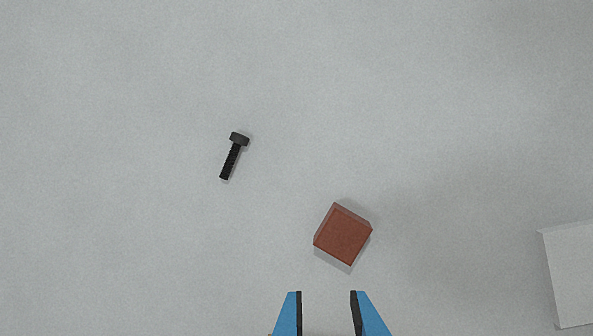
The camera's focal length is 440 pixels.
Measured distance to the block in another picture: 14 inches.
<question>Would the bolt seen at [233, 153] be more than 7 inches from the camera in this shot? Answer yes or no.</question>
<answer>Yes.</answer>
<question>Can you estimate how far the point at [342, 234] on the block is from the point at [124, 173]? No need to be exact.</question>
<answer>5 inches.</answer>
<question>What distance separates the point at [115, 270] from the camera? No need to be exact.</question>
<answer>11 inches.</answer>
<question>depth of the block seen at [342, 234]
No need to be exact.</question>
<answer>10 inches.</answer>
